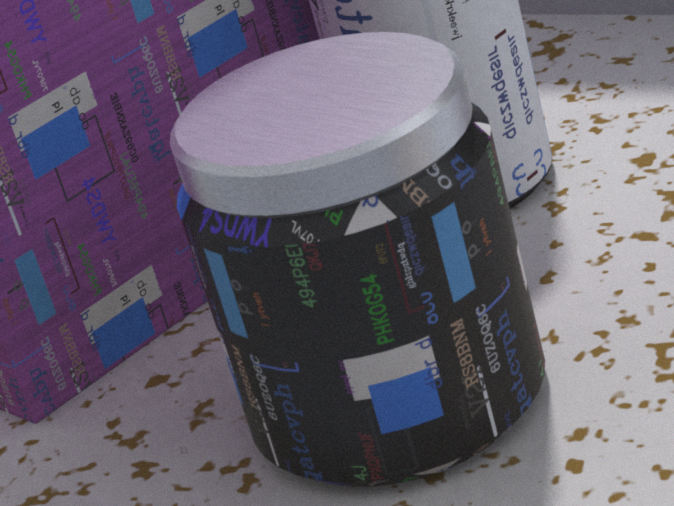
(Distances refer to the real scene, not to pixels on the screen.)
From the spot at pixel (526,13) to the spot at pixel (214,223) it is 317 mm.
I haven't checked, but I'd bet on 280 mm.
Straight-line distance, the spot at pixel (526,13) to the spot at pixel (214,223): 317 mm.
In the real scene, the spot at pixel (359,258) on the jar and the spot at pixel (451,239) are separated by 26 mm, point to point.
